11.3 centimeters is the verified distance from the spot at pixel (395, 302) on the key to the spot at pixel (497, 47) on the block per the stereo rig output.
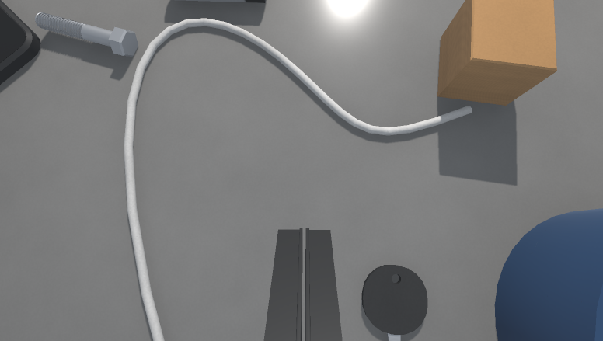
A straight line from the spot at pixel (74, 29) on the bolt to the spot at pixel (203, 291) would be 14.4 centimeters long.
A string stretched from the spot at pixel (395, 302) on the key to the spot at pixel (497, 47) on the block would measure 11.3 centimeters.
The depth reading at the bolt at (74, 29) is 15.7 centimeters.
